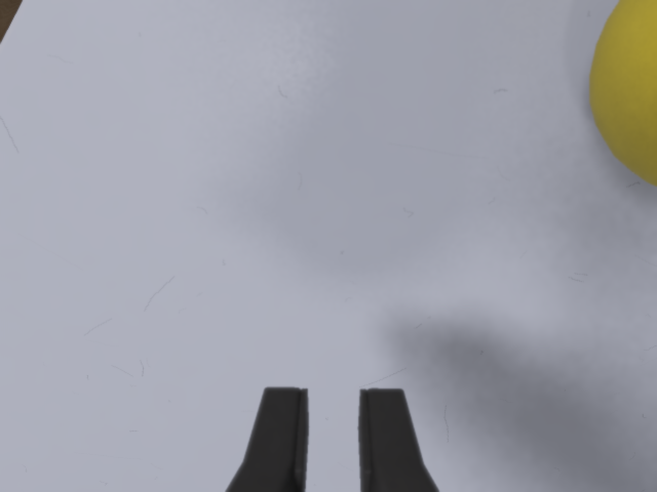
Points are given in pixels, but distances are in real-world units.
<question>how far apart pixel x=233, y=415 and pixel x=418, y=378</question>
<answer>I get 9 centimeters.</answer>
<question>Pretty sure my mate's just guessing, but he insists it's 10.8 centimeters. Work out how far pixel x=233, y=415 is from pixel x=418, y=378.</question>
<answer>9 centimeters or so.</answer>
